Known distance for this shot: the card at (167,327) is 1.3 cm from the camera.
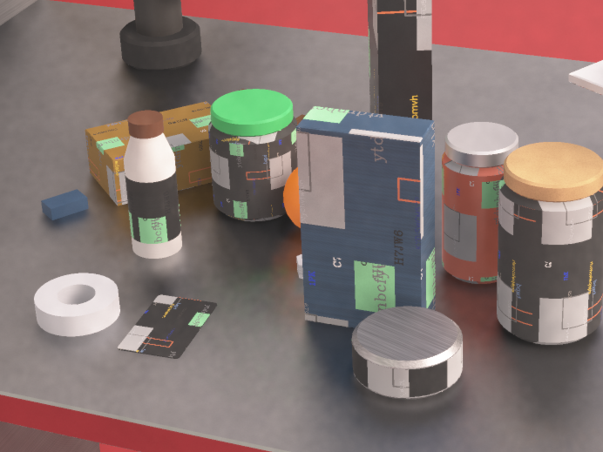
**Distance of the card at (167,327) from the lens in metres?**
I think there's been a mix-up: it looks like 1.319 meters, not 1.3 cm.

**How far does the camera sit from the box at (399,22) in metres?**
1.435 meters.

